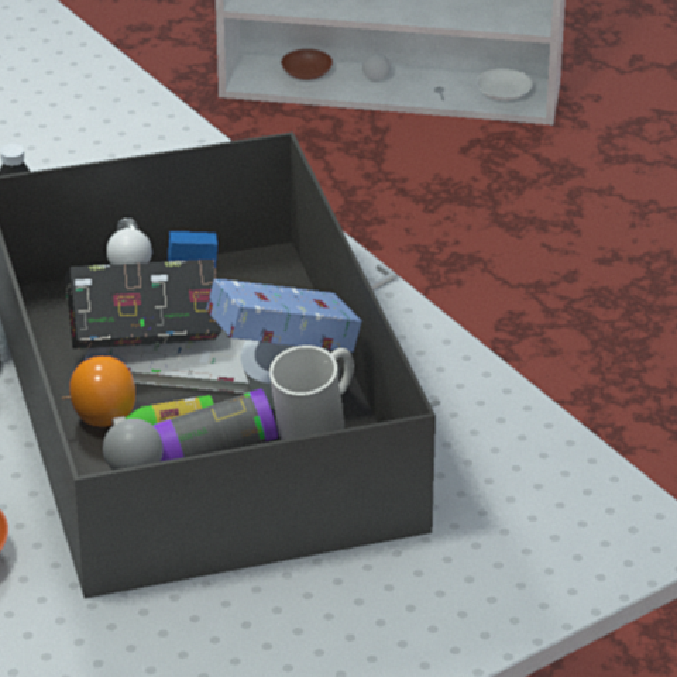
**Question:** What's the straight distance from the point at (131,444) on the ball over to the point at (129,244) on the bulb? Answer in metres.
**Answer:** 0.38

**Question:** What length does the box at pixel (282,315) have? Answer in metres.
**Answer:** 0.18

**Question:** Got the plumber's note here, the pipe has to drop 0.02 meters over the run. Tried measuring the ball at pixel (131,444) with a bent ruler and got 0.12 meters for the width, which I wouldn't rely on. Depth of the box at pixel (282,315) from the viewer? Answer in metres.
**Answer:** 2.91

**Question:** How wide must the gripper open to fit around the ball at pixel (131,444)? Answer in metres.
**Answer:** 0.06

